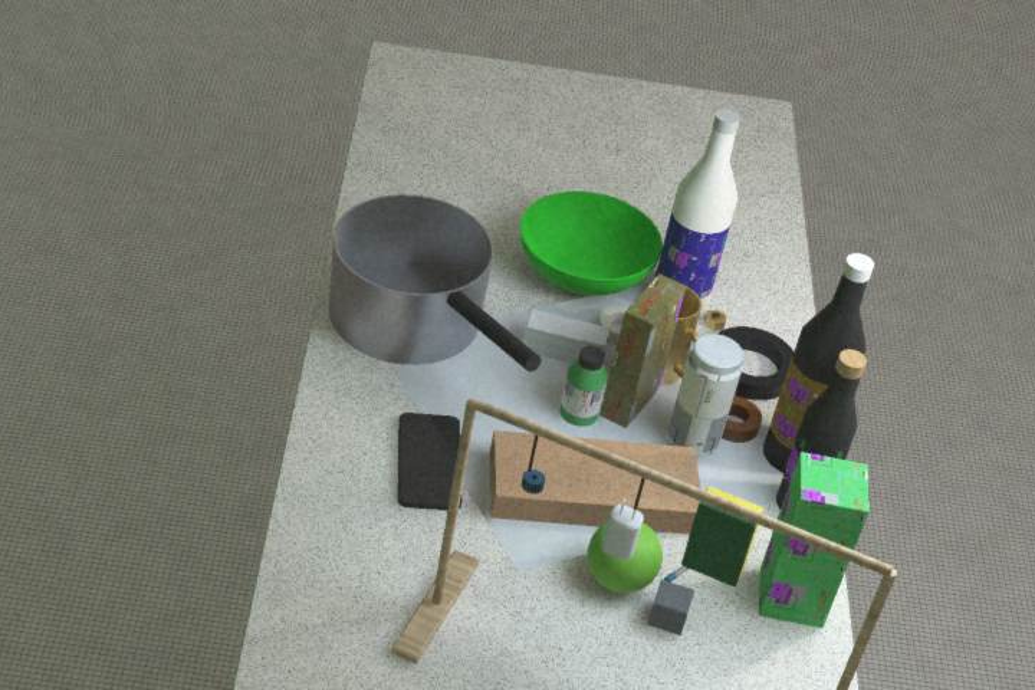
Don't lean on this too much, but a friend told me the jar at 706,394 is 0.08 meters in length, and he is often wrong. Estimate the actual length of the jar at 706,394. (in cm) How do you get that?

Distance from the camera ≈ 212.0 cm
Opposite edges: (689, 446), (723, 336)
Apparent size = √((723 − 689)² + (446 − 336)²) = 115 px
Focal length ≈ 1810 px
Physical size = distance from the camera × apparent size / focal length = 212.0 × 115 / 1810 = 13.5 cm
